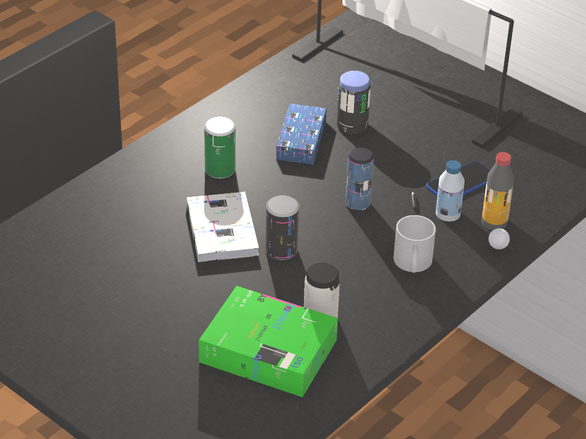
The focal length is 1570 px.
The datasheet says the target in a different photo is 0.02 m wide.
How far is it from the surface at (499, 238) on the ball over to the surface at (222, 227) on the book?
0.56 m
